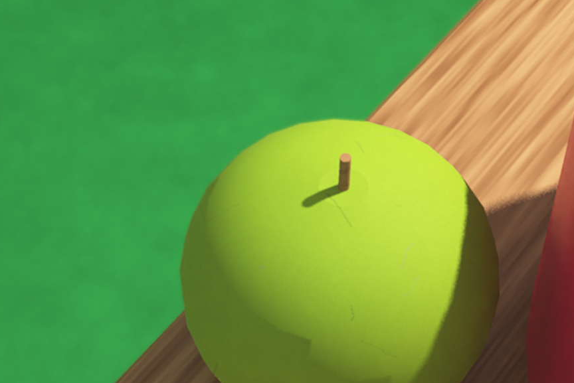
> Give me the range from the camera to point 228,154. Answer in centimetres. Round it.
I'd estimate 129 centimetres.
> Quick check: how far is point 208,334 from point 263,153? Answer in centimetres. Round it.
About 4 centimetres, straight-line.
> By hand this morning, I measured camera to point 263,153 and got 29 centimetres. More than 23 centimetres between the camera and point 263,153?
Yes
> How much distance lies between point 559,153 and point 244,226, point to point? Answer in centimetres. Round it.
It comes to 13 centimetres.
